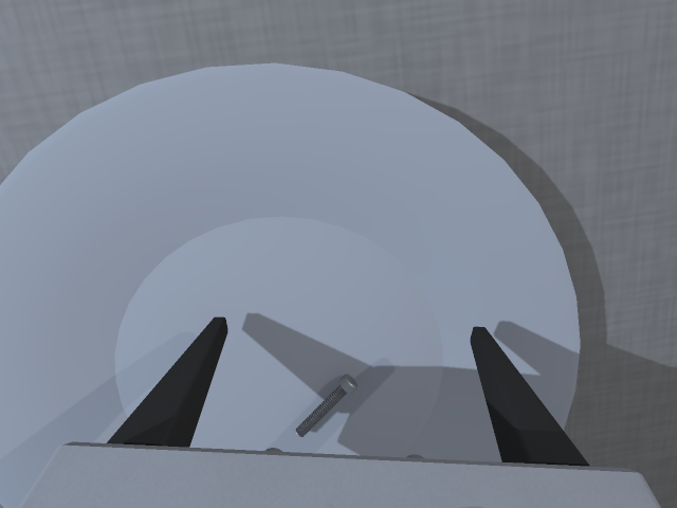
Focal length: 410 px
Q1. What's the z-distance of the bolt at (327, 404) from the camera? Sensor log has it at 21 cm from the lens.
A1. 21 cm

